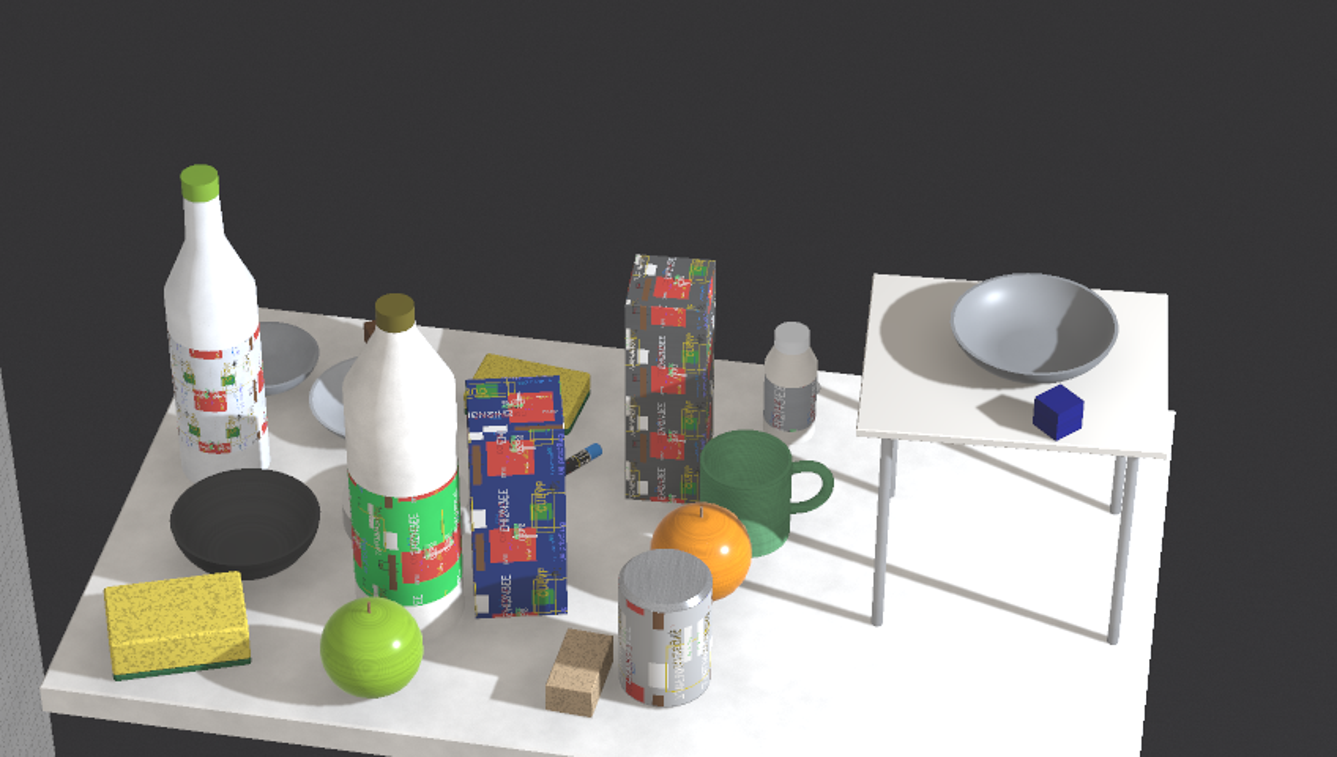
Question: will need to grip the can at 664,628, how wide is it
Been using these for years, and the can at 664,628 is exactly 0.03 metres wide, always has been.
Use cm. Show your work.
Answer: True size ≈ 3.0 cm (as stated)
No estimate is needed, so the answer is 3.0 cm.
